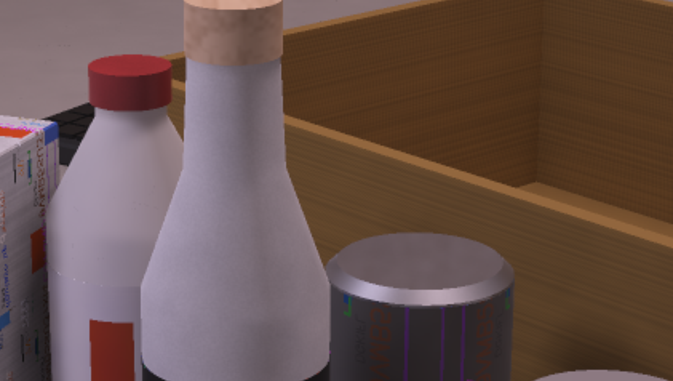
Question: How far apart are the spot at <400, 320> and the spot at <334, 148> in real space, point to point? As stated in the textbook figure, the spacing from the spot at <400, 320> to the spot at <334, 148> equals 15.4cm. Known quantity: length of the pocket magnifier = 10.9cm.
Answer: 15.4cm.

